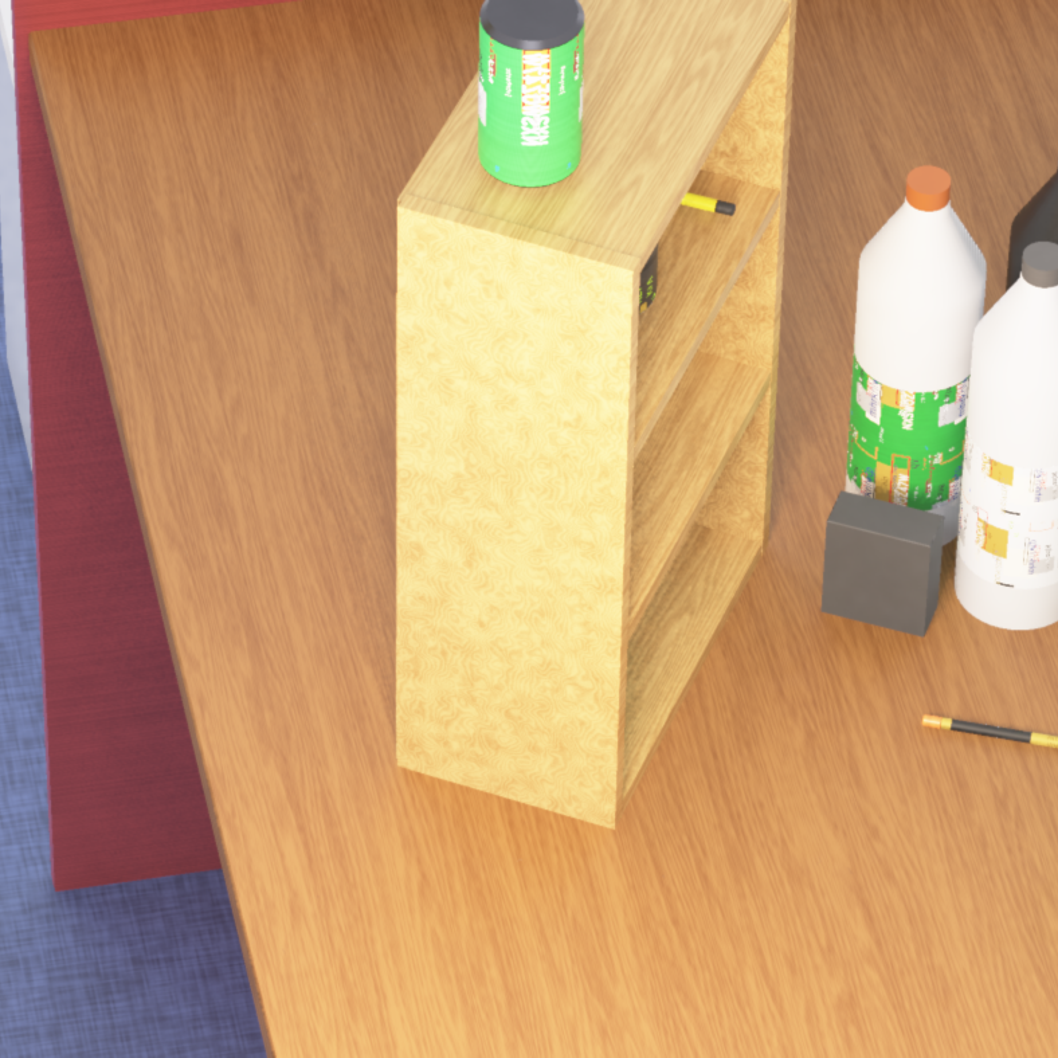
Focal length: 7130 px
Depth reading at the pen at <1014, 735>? 4.91 metres
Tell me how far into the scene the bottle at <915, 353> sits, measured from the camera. 4.92 metres
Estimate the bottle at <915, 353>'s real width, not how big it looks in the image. 0.08 metres
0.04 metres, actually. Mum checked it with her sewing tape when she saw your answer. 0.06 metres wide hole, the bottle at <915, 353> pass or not Yes
